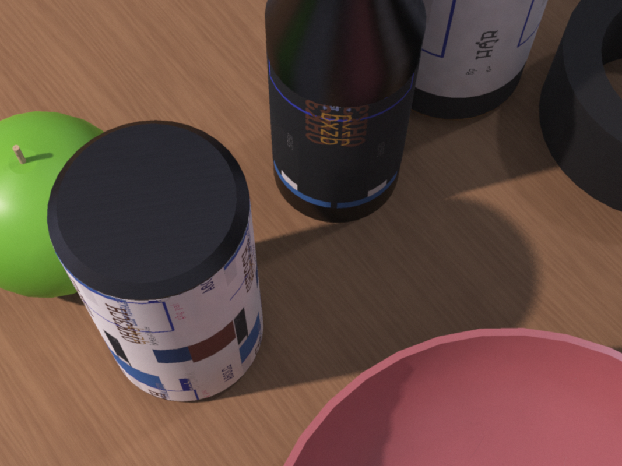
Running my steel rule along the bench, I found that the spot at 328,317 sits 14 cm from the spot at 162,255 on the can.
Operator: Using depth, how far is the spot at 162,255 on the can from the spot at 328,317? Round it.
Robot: 14 cm
